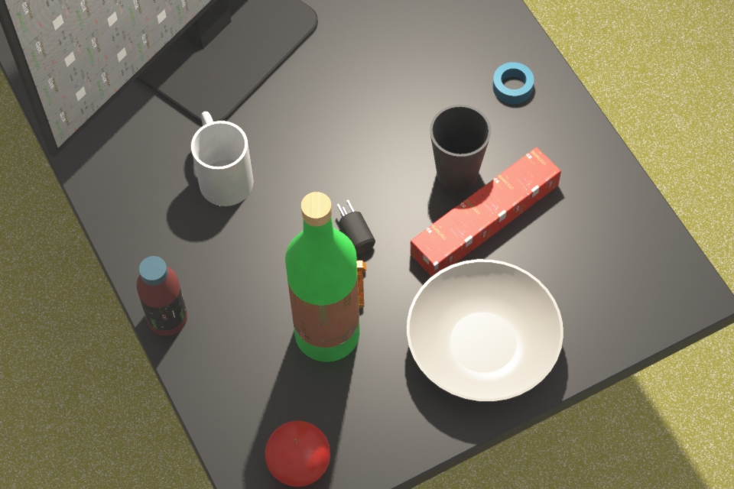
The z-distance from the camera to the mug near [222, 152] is 6.3 ft.
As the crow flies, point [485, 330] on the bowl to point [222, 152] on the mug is 1.3 ft.
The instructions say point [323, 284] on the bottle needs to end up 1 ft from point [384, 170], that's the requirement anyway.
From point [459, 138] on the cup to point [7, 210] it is 3.3 ft.
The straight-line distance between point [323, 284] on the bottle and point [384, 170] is 1.1 ft.
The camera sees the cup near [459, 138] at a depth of 6.3 ft.
